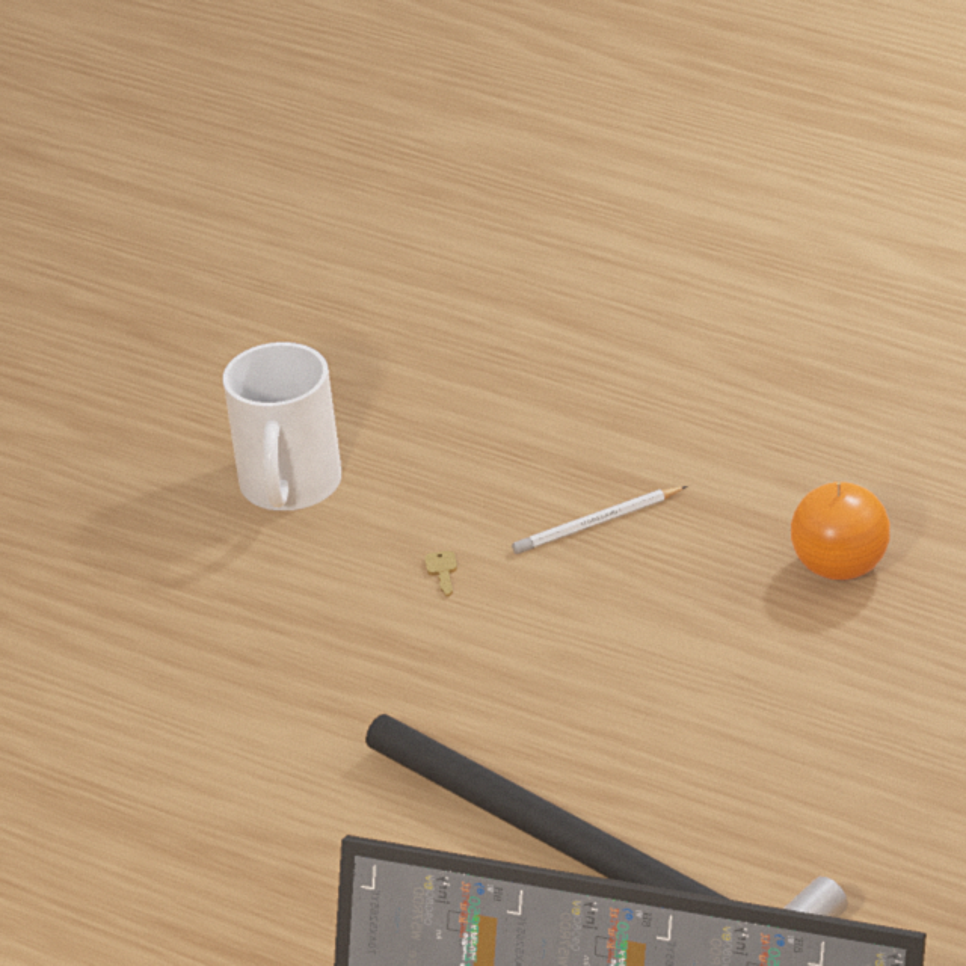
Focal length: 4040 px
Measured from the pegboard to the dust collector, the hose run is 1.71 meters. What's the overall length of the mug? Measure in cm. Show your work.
Depth ≈ 280.8 cm
Edge pixels: (271, 345), (294, 509)
Apparent size = √((294 - 271)² + (509 - 345)²) = 166 px
Real size = depth × apparent size / focal length = 280.8 × 166 / 4040 = 11.5 cm
